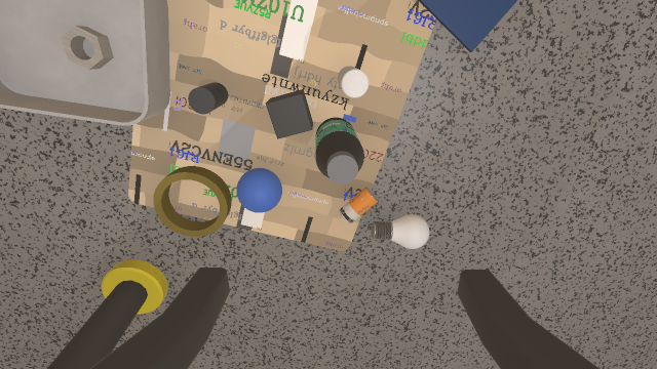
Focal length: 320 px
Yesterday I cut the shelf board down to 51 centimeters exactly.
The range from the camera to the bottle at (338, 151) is 32 centimeters.
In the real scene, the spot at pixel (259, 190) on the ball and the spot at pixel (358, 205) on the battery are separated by 13.5 centimeters, point to point.
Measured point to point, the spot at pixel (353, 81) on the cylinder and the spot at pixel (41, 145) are 40.9 centimeters apart.
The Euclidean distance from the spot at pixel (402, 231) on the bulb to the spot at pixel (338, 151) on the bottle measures 17.9 centimeters.
